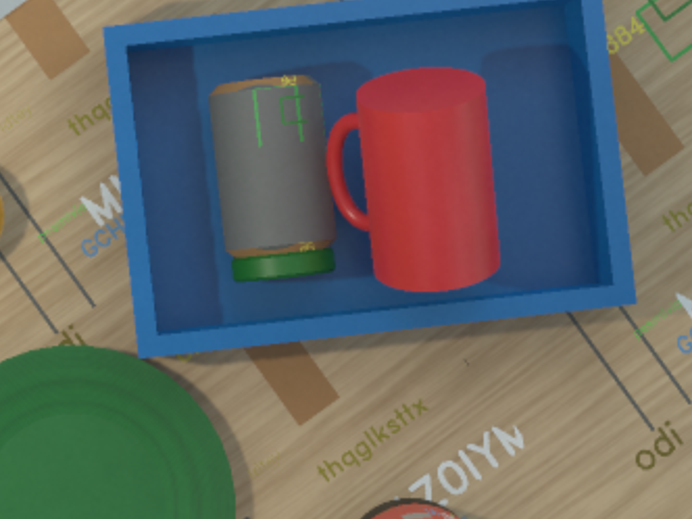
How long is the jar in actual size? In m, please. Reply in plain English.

The longest visible dimension of the jar is 0.12 metres.

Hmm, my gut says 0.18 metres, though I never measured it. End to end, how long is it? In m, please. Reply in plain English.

The true length of the jar, not its pixel size, is 0.12 metres.

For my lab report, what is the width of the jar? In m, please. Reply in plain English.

The physical width of the jar comes out to 0.06 metres.

